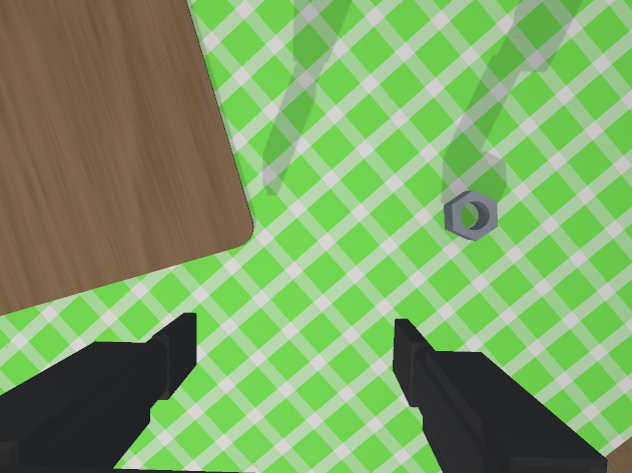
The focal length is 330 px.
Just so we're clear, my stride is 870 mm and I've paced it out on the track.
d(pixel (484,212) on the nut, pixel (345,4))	149 mm
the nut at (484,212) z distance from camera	195 mm
